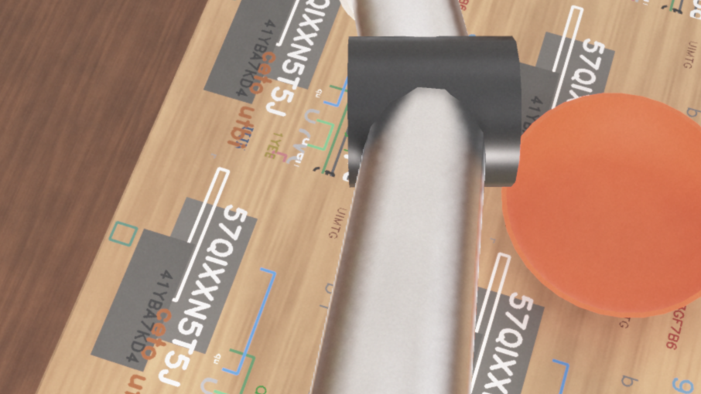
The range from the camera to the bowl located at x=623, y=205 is 29 inches.
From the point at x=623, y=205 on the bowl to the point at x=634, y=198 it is 0.4 inches.
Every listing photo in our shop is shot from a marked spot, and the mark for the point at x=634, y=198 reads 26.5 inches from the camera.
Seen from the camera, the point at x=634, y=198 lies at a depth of 26.5 inches.
